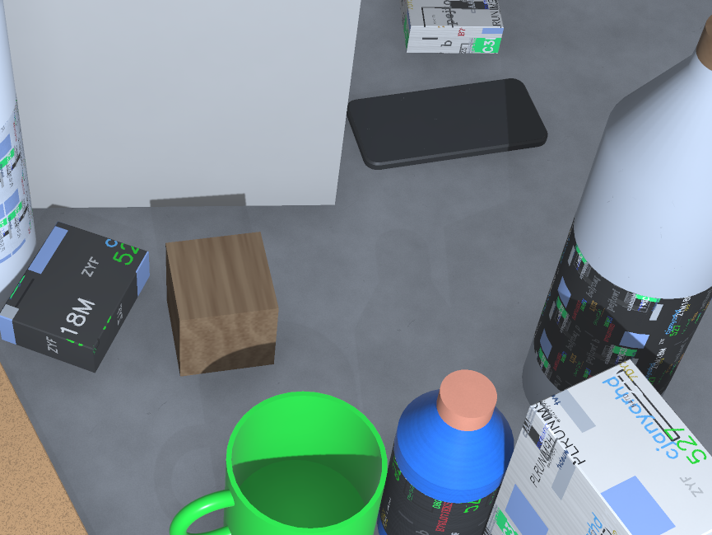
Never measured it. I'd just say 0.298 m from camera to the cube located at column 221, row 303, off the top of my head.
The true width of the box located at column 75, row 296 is 0.073 m.
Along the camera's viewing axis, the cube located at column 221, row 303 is 0.854 m out.
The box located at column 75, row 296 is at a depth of 0.897 m.
